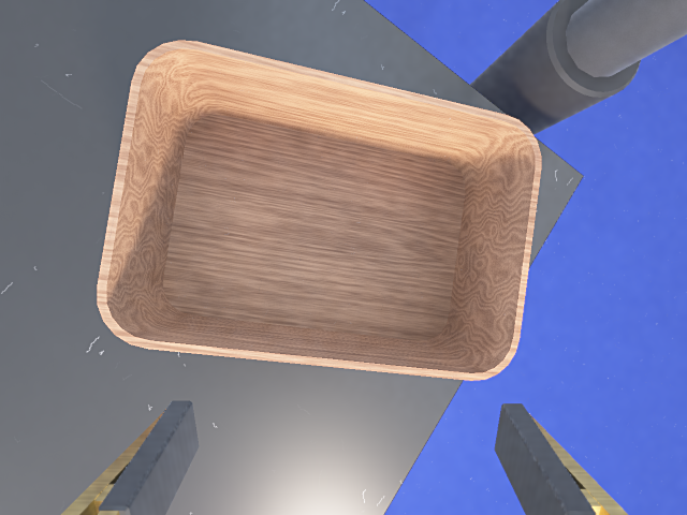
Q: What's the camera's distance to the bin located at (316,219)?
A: around 26.4 cm
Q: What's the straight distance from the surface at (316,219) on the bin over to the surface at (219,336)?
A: around 10.9 cm
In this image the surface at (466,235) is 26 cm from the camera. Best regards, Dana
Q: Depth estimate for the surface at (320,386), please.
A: around 25.5 cm
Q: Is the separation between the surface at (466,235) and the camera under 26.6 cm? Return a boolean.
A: true
